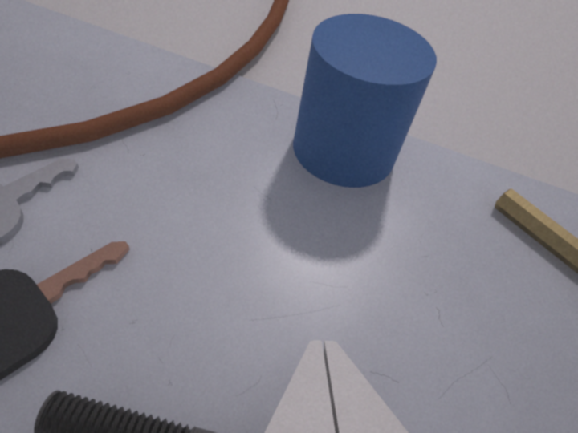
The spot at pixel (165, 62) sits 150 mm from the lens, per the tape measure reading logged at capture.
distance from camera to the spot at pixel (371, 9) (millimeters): 192
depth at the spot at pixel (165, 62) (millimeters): 150
